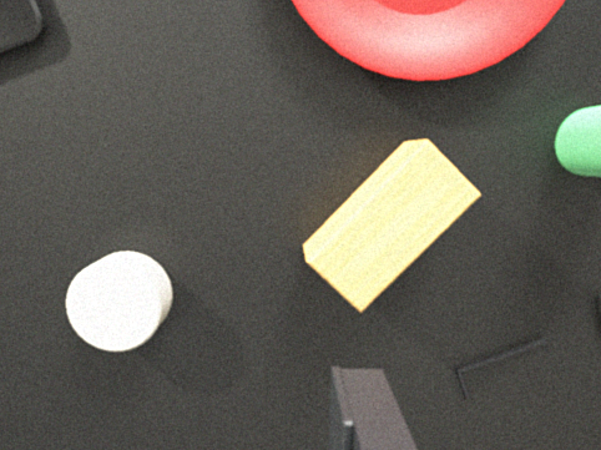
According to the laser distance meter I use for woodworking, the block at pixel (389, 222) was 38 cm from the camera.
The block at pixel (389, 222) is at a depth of 38 cm.
